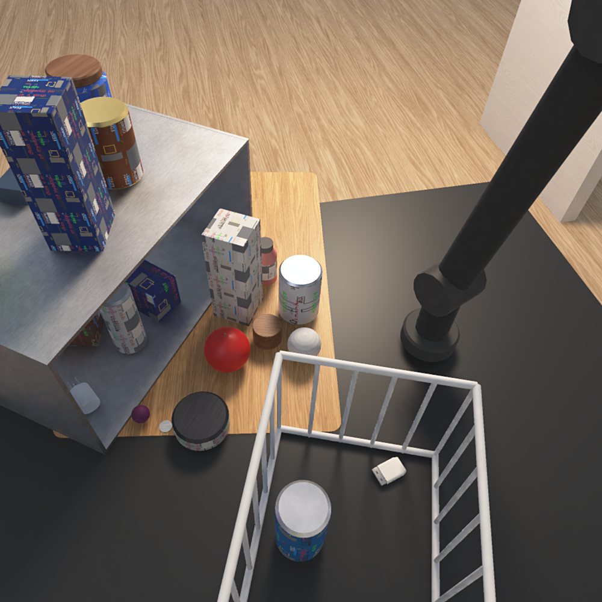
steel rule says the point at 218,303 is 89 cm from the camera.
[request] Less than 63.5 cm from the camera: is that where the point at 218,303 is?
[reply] no
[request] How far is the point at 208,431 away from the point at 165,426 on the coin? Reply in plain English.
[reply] A straight line from the point at 165,426 on the coin to the point at 208,431 would be 8.2 cm long.
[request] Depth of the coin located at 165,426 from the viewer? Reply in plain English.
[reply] Along the camera's viewing axis, the coin located at 165,426 is 78.2 cm out.
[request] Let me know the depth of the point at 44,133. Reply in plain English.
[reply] The camera sees the point at 44,133 at a depth of 54 cm.
